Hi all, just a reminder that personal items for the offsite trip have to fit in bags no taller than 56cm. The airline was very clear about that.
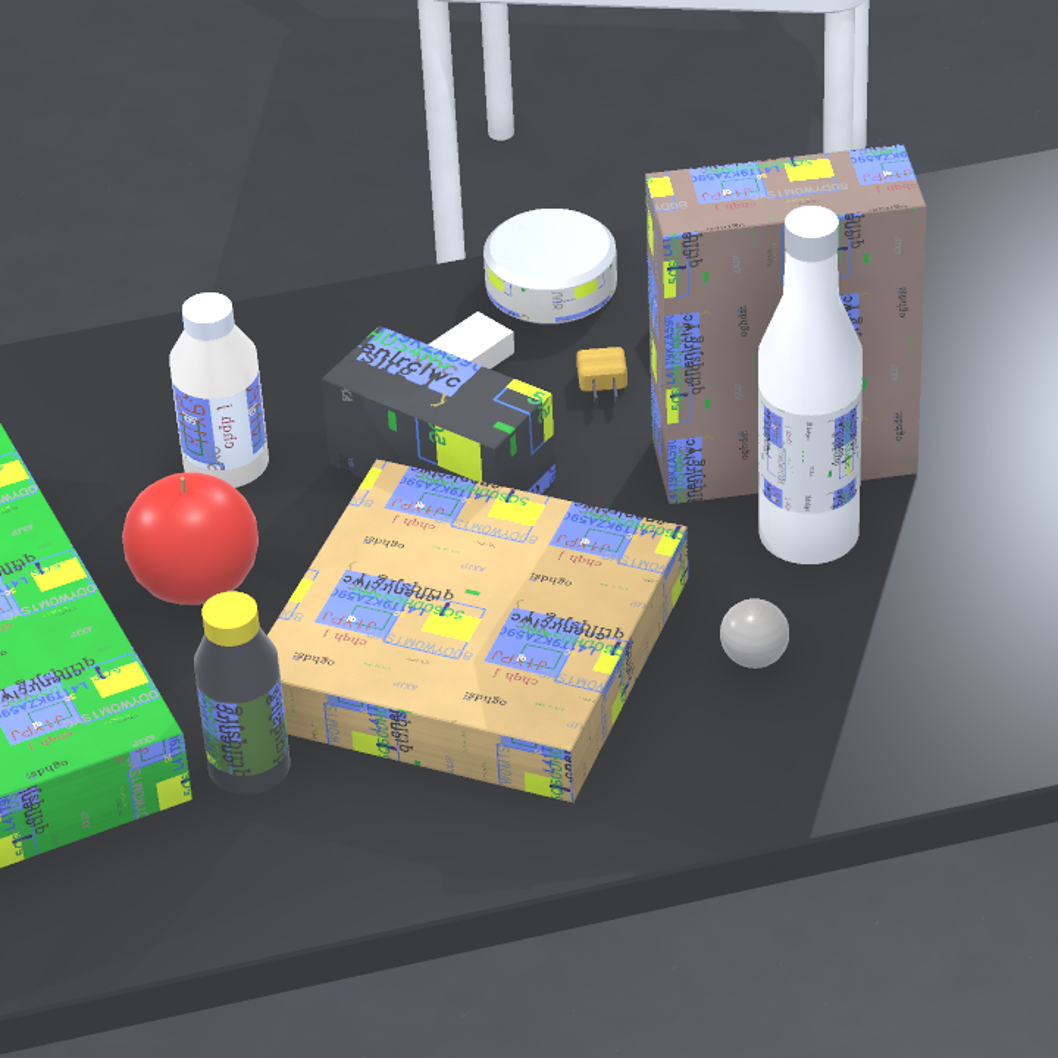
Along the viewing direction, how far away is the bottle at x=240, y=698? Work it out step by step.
Real span ≈ 4.5 cm
Edge pixels: (199, 697), (281, 688)
Span in the image = sqrt((281 - 199)^2 + (697 - 688)^2) = 82 px
Focal length ≈ 3820 px
Depth = focal length * real span / span in the image = 3820 * 4.5 / 82 = 209.6 cm
